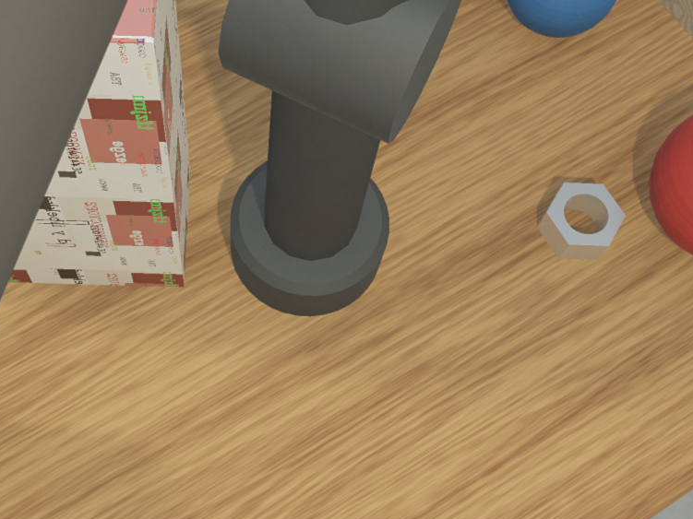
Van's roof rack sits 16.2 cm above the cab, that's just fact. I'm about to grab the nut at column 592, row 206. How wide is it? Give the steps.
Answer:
Distance: about 48.1 cm
Endpoints: (550, 203), (611, 239)
Span in the image = sqrt((611 - 550)^2 + (239 - 203)^2) = 71 px
Focal length: about 1030 px
True span = distance * span in the image / focal length = 48.1 * 71 / 1030 = 3.3 cm
